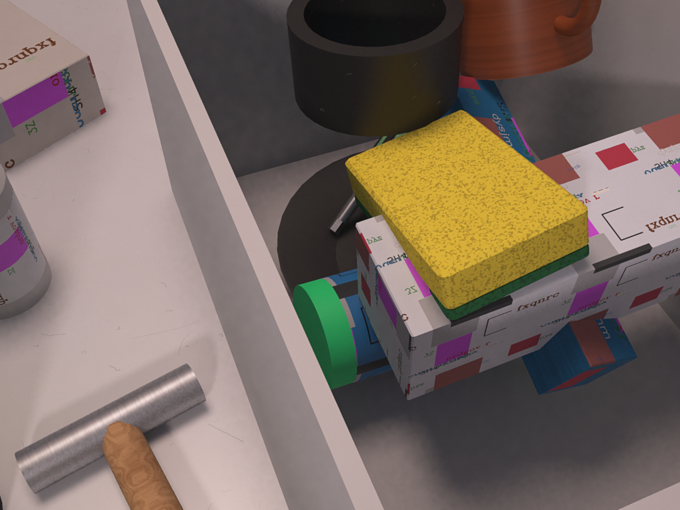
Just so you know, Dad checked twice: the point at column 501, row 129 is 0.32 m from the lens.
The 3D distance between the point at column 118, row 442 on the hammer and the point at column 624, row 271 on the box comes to 0.21 m.
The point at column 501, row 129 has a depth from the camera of 0.32 m.
